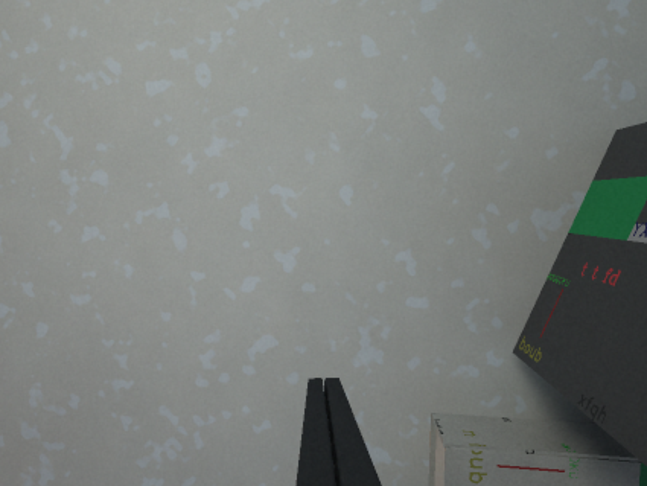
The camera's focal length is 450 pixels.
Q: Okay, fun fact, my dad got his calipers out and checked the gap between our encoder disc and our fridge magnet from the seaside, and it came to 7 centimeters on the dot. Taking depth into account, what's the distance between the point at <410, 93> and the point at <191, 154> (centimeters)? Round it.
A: approx. 9 centimeters
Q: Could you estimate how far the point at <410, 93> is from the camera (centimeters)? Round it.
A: approx. 17 centimeters
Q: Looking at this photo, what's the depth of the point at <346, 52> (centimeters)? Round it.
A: approx. 17 centimeters
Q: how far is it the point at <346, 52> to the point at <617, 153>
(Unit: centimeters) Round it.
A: approx. 10 centimeters
